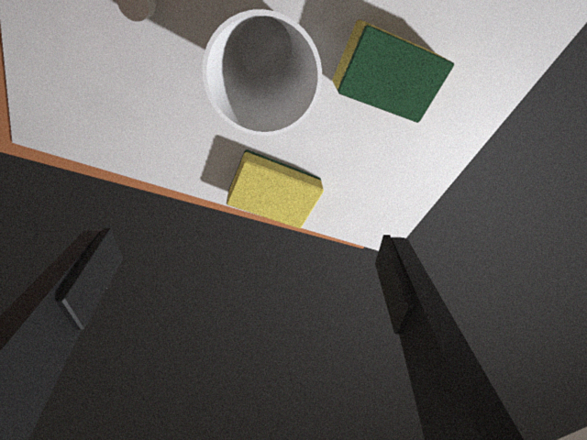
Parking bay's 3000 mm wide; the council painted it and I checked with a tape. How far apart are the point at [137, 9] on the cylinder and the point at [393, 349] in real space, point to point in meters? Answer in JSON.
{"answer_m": 2.427}

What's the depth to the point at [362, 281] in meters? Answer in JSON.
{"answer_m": 1.801}

